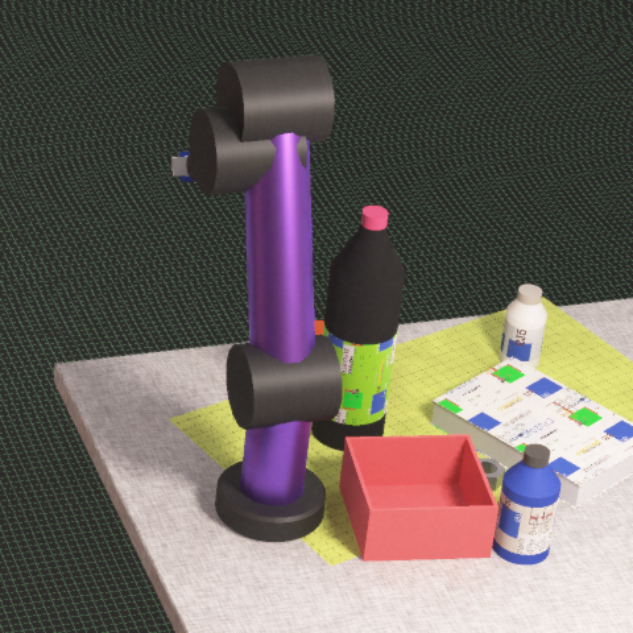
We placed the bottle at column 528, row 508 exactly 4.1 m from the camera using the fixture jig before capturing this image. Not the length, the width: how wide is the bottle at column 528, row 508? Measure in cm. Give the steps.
Distance from the camera = 410.0 cm (from the question)
Edges: (500, 499), (555, 508)
Size in pixels = √((555 - 500)² + (508 - 499)²) = 56 px
Focal length ≈ 2750 px
Actual size = distance from the camera · size in pixels / focal length = 410.0 · 56 / 2750 = 8.3 cm
